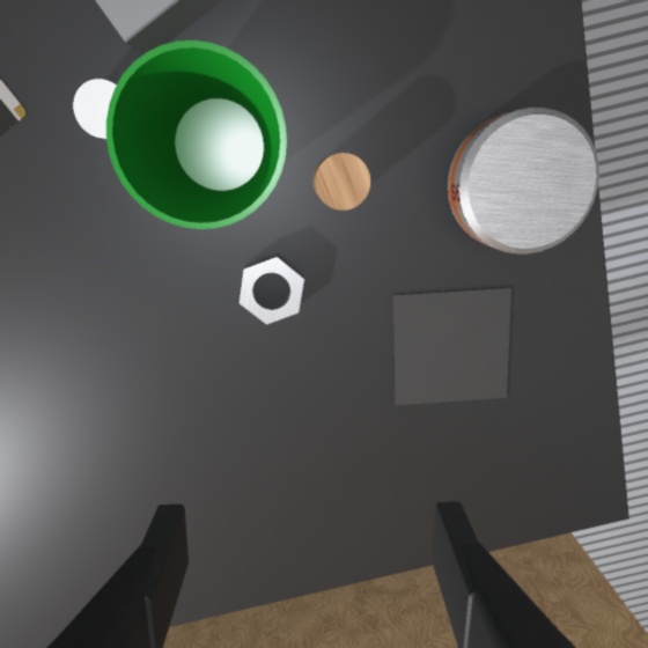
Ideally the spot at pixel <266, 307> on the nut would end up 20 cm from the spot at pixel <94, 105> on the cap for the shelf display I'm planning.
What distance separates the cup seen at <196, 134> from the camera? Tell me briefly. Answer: The depth of the cup seen at <196, 134> is 33.4 cm.
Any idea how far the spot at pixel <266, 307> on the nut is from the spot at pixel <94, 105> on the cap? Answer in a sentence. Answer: The direct distance between the spot at pixel <266, 307> on the nut and the spot at pixel <94, 105> on the cap works out to 15.4 cm.
